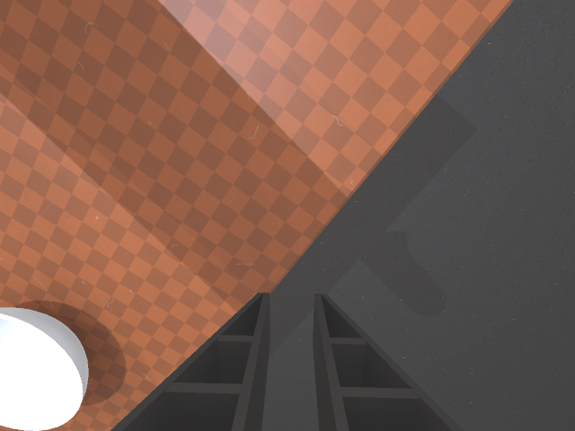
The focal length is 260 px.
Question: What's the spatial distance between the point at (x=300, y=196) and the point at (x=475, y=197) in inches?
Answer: About 36.2 in

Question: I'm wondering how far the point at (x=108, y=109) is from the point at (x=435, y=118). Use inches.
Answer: About 34.1 in

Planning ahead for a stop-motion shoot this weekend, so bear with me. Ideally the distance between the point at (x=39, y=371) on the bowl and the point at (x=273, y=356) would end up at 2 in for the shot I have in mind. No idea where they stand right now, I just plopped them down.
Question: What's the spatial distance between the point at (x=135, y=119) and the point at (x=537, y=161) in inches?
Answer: About 42.3 in

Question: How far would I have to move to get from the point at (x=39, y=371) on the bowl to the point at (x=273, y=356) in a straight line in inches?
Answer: About 39.3 in

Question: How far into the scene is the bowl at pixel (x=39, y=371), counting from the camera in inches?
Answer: About 6.6 in

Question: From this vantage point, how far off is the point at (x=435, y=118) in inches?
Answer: About 30.5 in

